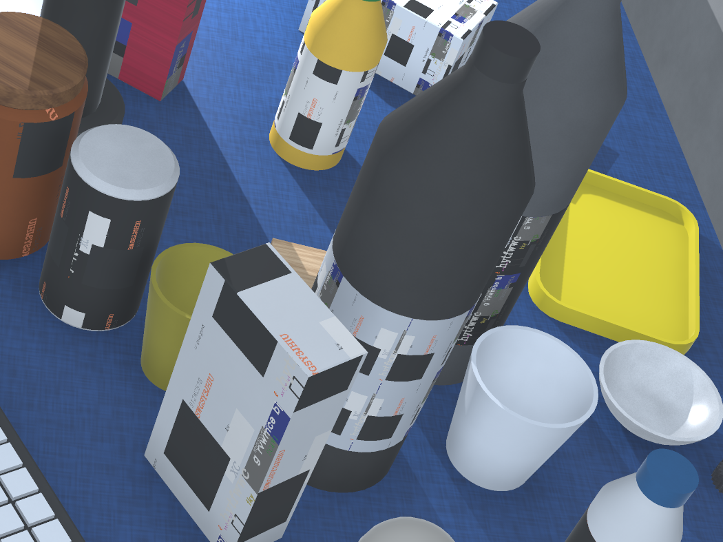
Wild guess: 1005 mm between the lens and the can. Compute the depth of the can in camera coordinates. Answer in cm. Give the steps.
Physical span ≈ 13.2 cm
Edge pixels: (83, 328), (133, 126)
Span in the image = √((133 - 83)² + (328 - 126)²) = 208 px
Focal length ≈ 1540 px
Distance = focal length × physical span / span in the image = 1540 × 13.2 / 208 = 97.7 cm
